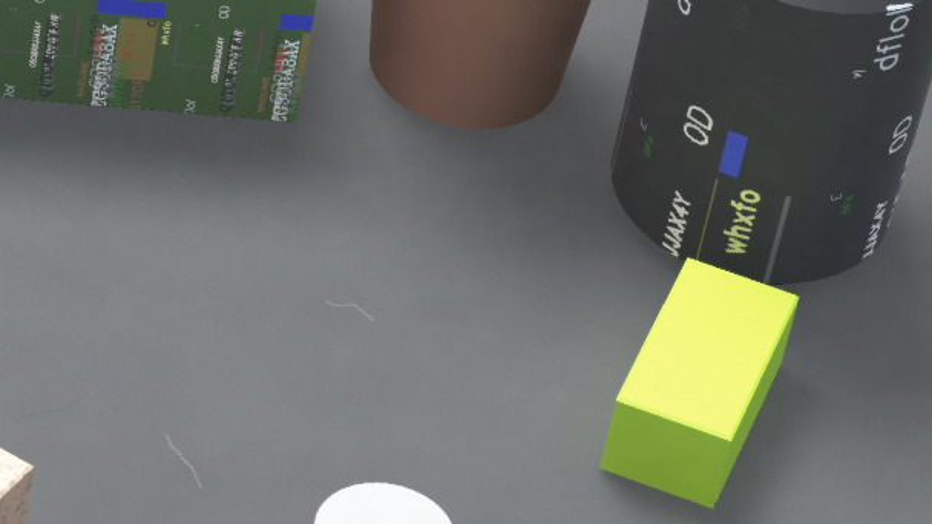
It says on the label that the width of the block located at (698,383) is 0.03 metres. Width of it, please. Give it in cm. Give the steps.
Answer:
Actual size = 3.0 cm (given)
Answer: 3.0 cm
